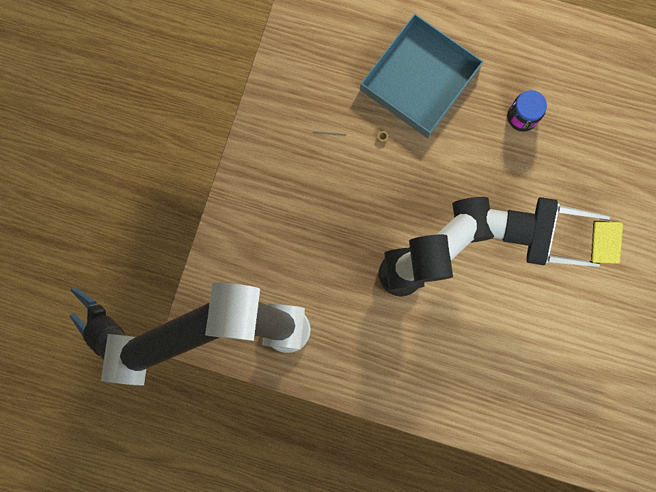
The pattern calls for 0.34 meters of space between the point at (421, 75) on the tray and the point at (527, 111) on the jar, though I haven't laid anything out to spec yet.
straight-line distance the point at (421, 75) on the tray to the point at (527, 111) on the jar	0.28 meters
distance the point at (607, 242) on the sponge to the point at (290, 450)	1.41 meters
